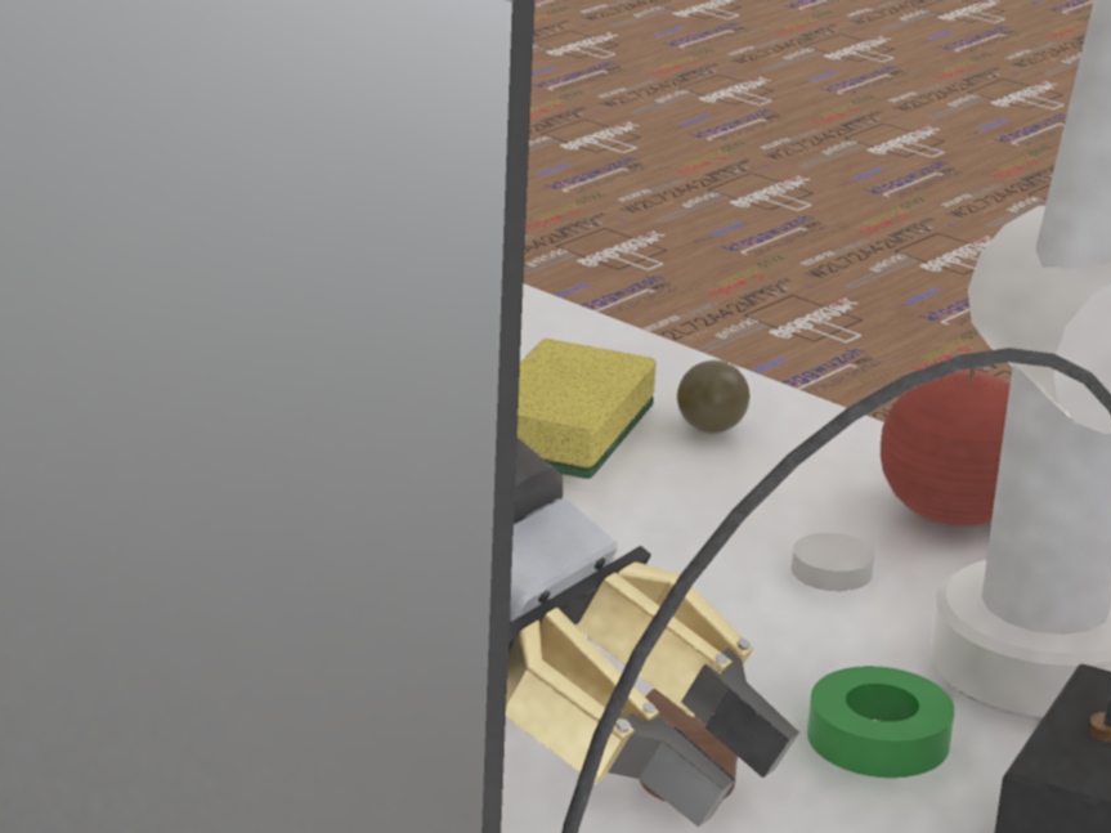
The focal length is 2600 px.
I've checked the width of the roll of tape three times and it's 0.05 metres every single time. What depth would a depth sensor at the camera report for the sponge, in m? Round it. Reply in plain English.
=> It's 1.13 metres away.
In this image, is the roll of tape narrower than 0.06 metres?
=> Yes
